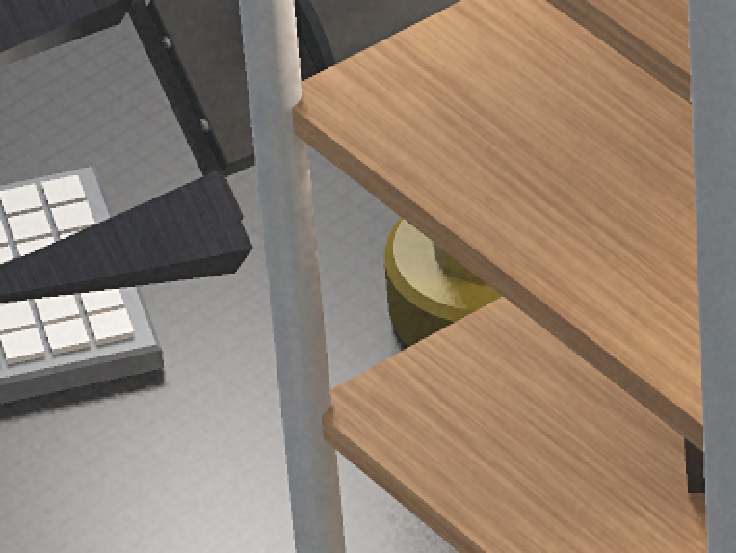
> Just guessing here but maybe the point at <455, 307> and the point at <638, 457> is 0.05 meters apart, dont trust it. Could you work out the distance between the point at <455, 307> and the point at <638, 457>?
approx. 0.44 meters
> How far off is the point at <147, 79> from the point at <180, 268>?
approx. 0.44 meters
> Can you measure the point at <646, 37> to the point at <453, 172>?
approx. 0.18 meters
